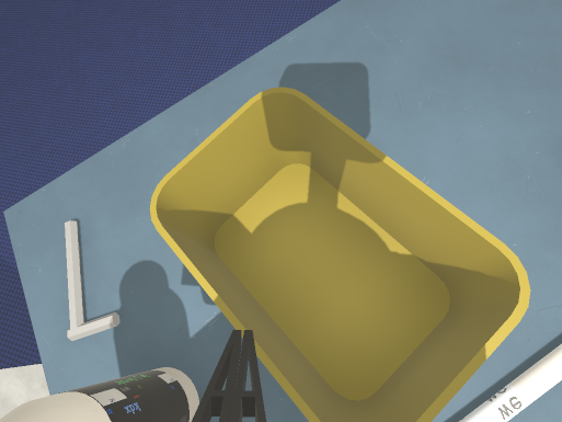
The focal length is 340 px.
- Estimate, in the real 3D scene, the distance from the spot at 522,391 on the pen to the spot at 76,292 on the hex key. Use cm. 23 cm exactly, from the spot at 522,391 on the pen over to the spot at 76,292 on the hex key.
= 23
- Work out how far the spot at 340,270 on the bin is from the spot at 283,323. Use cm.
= 4
